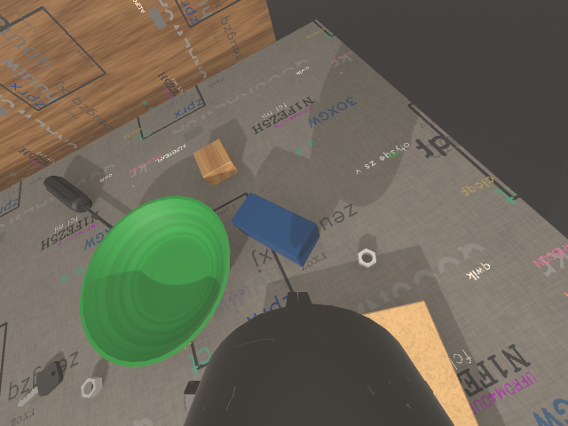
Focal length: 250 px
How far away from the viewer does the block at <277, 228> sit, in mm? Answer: 194
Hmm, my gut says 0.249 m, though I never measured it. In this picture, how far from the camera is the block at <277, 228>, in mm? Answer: 194
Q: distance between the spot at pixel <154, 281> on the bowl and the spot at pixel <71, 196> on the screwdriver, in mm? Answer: 155
